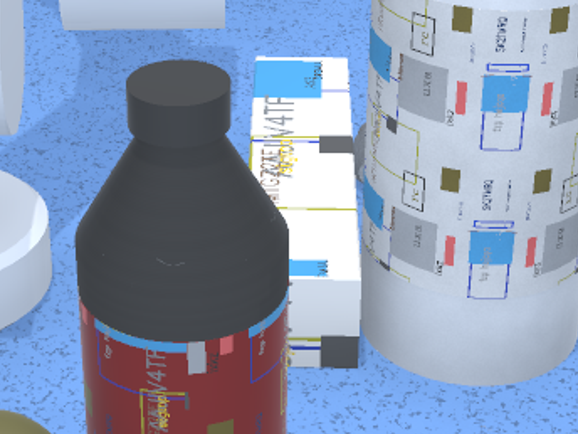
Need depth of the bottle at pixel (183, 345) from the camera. About 43.3 centimetres.
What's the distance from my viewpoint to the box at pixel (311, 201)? About 61.3 centimetres.
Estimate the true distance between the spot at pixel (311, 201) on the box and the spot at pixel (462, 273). About 8.4 centimetres.
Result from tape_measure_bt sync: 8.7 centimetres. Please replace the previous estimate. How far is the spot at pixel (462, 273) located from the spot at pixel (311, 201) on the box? 8.7 centimetres.
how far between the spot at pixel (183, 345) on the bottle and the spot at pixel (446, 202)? About 15.1 centimetres.
